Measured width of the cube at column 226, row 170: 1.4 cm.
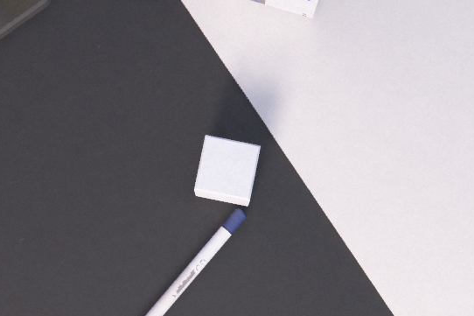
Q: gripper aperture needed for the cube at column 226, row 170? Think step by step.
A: Physical span = 1.4 cm (given)
Answer: 1.4 cm
